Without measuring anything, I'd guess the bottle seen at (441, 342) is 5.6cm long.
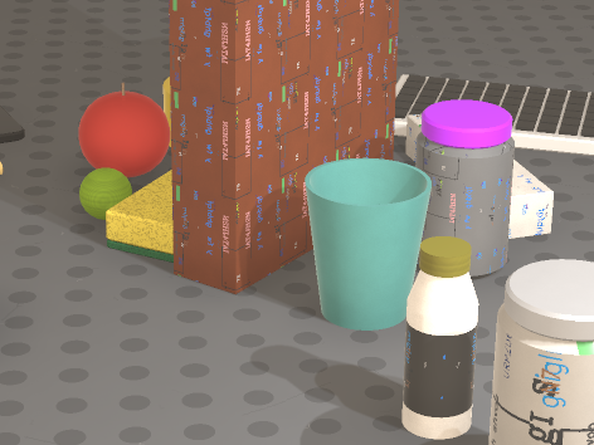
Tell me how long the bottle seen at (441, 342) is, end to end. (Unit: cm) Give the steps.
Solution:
Depth: about 99.2 cm
Endpoints: (435, 438), (446, 236)
Size in the image = sqrt((446 - 435)^2 + (438 - 236)^2) = 202 px
Focal length: about 1680 px
Actual size = depth * size in the image / focal length = 99.2 * 202 / 1680 = 11.9 cm
